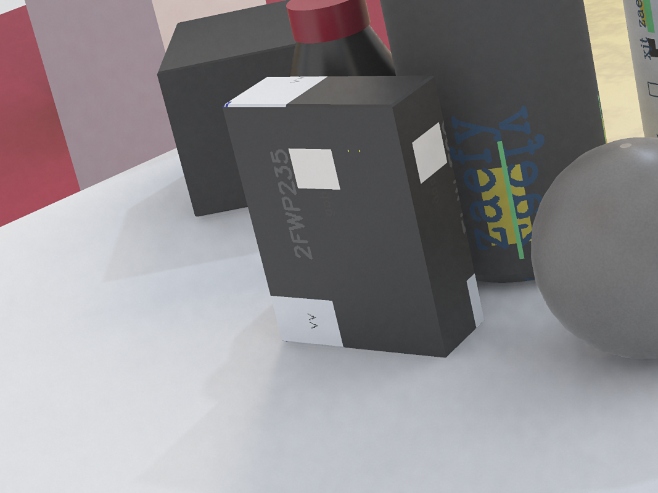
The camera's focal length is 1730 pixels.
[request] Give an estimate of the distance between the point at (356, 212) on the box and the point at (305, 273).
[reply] 3.8 cm
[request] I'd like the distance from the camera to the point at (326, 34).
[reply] 64.7 cm
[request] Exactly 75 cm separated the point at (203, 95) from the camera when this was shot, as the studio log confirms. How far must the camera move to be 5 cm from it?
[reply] 70 cm
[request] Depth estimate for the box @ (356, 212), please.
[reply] 58.9 cm
